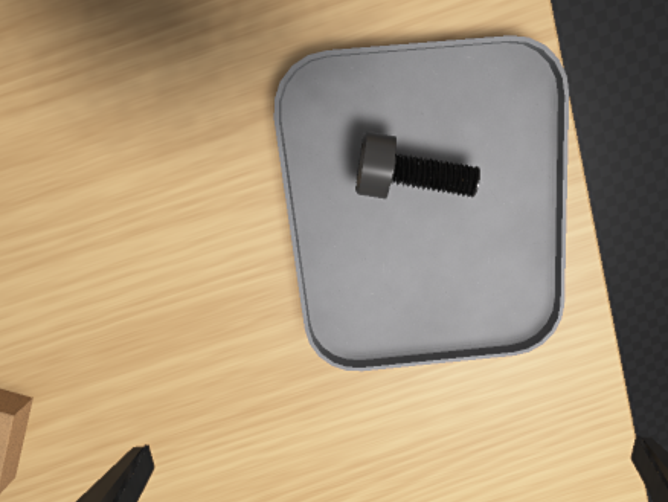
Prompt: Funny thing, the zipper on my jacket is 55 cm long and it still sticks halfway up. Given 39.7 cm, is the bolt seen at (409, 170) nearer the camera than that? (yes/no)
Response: yes

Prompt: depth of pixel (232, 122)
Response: 36.4 cm

